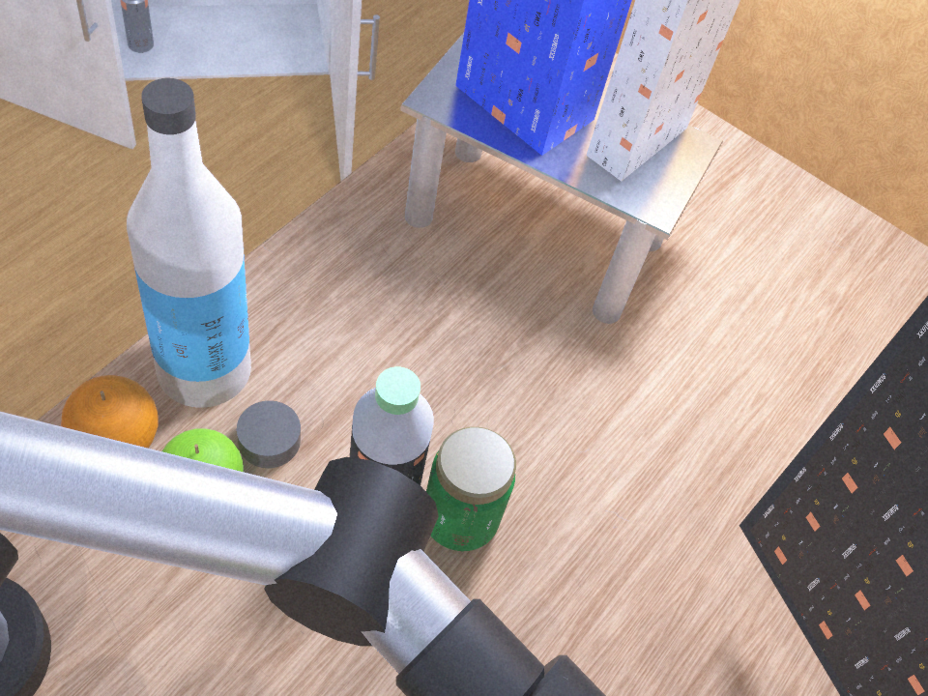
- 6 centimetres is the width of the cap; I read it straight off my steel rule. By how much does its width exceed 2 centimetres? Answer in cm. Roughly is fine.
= 4
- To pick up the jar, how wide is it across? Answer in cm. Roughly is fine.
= 7
